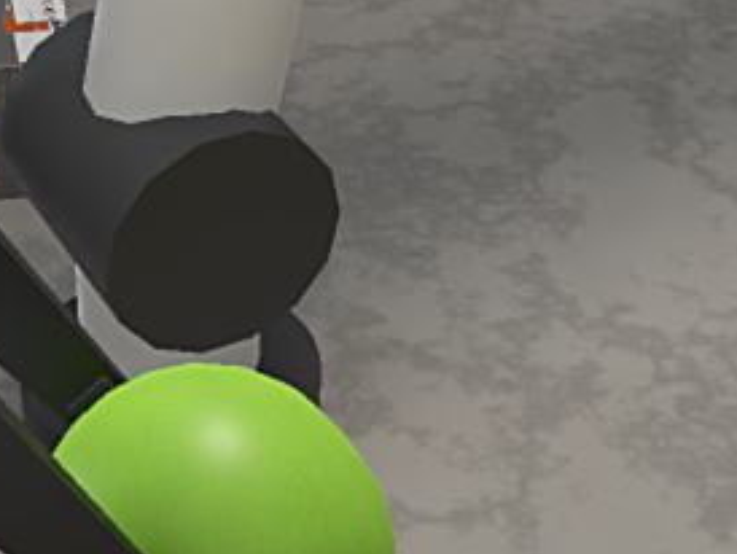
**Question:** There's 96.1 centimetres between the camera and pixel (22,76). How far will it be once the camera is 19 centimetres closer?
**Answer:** 77.1 centimetres

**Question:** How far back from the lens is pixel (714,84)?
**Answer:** 138.1 centimetres

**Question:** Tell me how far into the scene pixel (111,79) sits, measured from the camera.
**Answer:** 89.7 centimetres

